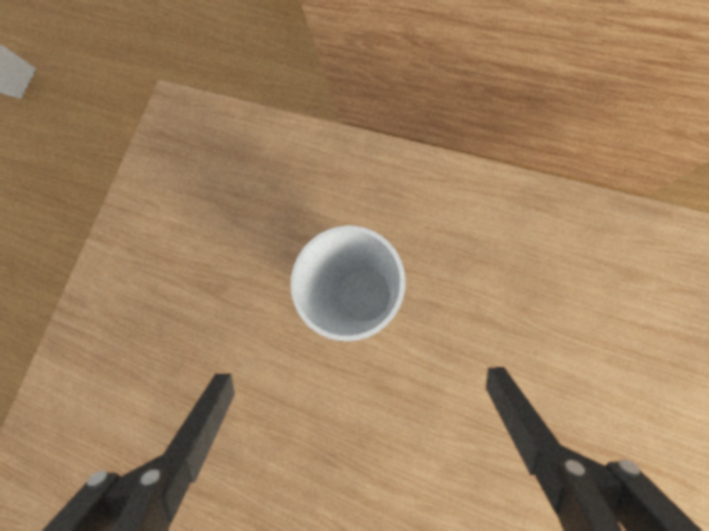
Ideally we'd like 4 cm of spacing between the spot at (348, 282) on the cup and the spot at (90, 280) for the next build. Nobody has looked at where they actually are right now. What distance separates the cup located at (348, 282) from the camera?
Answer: 35 cm
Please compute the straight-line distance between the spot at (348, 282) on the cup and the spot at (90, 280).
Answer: 29 cm
